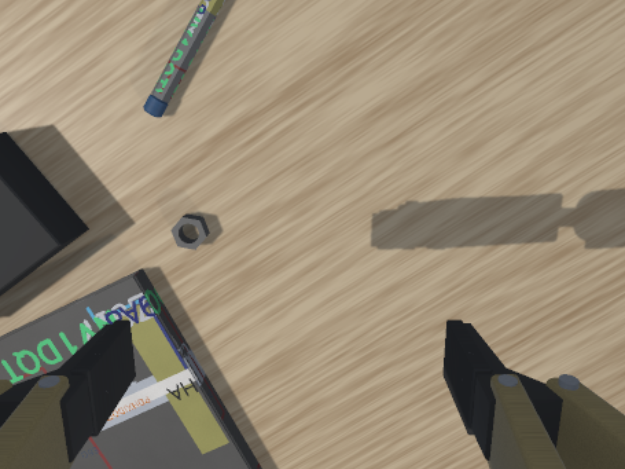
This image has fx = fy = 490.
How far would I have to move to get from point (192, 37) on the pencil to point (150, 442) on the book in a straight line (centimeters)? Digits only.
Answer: 21.8
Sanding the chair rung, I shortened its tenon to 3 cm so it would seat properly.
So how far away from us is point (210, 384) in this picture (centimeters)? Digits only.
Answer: 28.5
